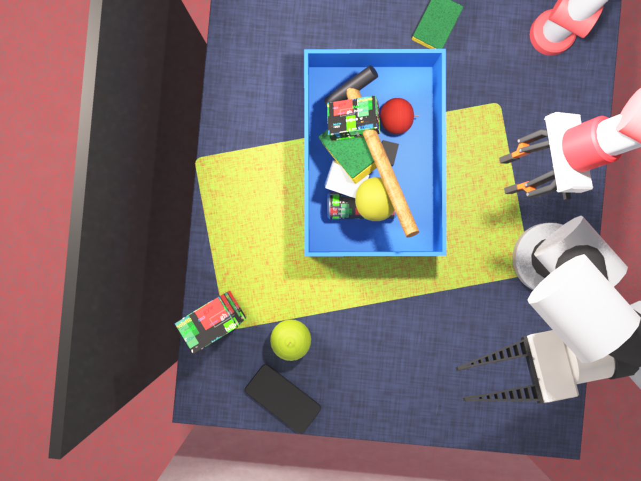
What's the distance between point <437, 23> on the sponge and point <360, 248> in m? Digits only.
0.46

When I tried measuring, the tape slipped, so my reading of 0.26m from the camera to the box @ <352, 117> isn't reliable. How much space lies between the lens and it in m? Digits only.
1.42

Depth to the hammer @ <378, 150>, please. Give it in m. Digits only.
1.39

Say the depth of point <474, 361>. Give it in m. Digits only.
1.26

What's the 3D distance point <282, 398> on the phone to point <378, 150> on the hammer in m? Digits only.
0.53

